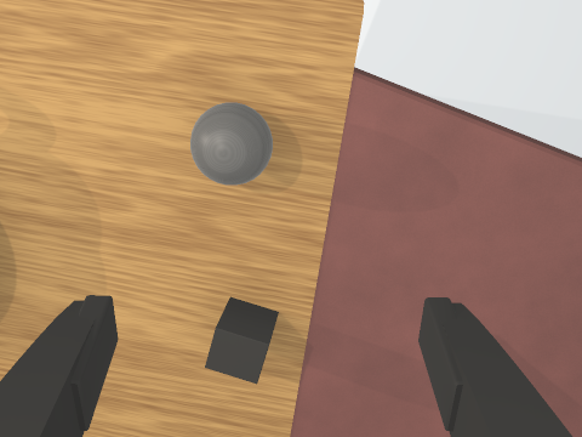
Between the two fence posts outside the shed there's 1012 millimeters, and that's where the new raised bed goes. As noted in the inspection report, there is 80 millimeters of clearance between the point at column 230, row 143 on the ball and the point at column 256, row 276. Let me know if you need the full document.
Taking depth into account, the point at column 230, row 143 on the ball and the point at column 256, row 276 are 80 millimeters apart.
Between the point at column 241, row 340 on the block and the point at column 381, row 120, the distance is 115 millimeters.
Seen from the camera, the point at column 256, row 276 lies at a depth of 305 millimeters.
